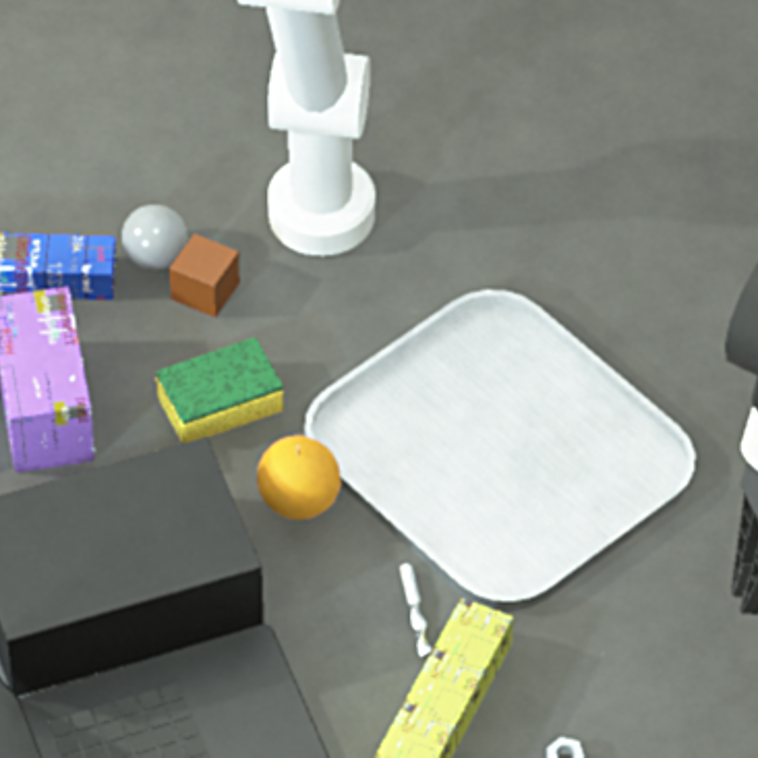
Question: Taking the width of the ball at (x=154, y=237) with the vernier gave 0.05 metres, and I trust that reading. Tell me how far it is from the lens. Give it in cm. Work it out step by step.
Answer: Real size ~ 5.0 cm (from the question)
Endpoints: (123, 237), (185, 237)
Apparent size = 185 - 123 = 62 px
Focal length ~ 5120 px
Depth = focal length * real size / apparent size = 5120 * 5.0 / 62 = 412.9 cm
